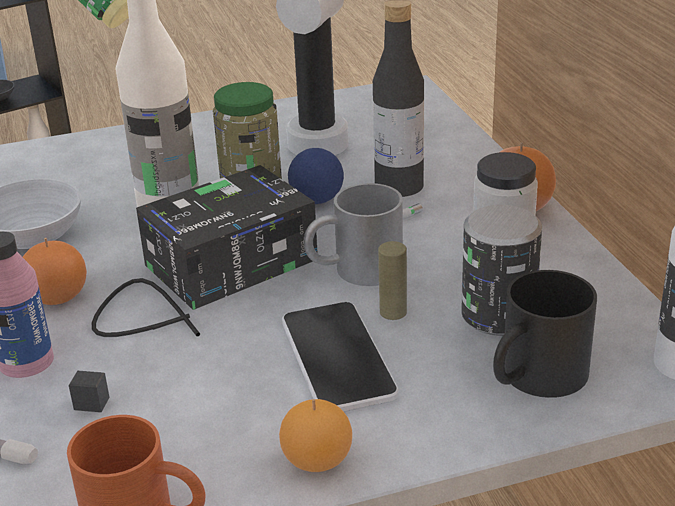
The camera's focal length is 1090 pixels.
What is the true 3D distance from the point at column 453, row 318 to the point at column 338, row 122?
approximately 16.3 inches
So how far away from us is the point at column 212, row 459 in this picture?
approximately 36.6 inches
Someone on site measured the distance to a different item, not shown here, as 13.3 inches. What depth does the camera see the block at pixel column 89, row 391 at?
approximately 38.4 inches
